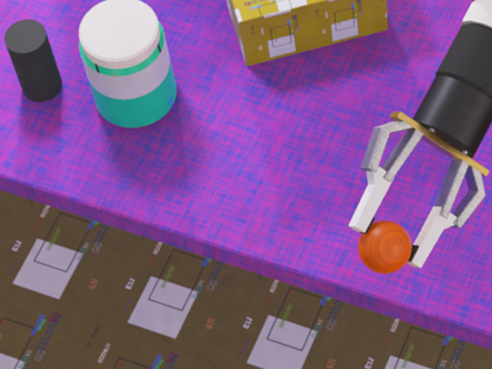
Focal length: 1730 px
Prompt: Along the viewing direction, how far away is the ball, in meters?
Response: 1.37 m

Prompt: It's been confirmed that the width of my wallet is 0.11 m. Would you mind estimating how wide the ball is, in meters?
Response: 0.04 m

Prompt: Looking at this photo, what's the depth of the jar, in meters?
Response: 1.52 m

